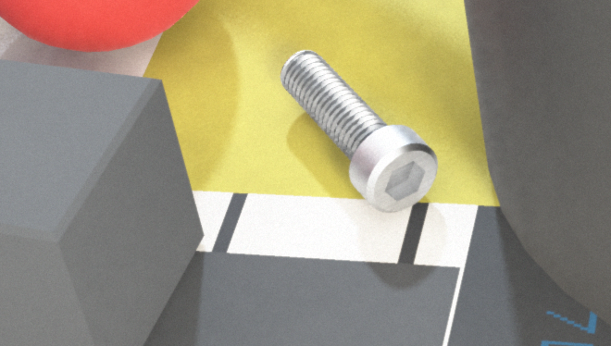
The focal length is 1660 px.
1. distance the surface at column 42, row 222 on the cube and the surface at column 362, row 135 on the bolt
8.8cm
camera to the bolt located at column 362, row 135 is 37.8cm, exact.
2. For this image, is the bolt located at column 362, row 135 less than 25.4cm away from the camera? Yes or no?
no
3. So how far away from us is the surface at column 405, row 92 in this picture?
40.9cm
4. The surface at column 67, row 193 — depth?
32.5cm
